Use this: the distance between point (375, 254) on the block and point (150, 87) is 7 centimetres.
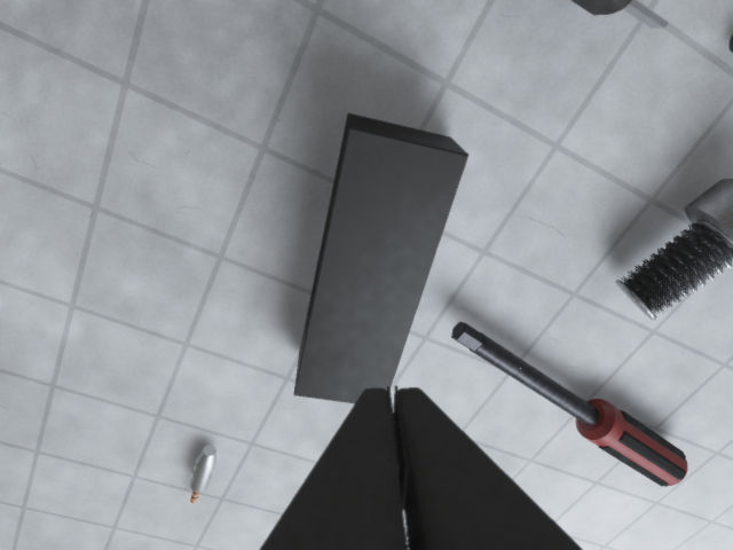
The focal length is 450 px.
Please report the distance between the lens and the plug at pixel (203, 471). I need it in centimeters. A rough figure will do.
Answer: 17 centimetres.
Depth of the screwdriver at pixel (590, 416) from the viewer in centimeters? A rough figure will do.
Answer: The camera is 16 centimetres from the screwdriver at pixel (590, 416).
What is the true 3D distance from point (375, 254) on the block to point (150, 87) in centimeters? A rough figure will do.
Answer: No need to estimate: it's 7 centimetres.
